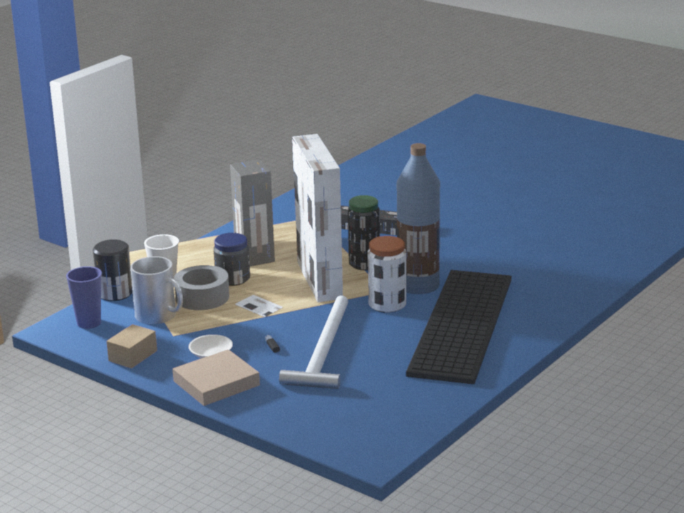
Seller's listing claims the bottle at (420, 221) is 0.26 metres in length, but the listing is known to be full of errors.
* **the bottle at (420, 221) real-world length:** 0.32 metres.
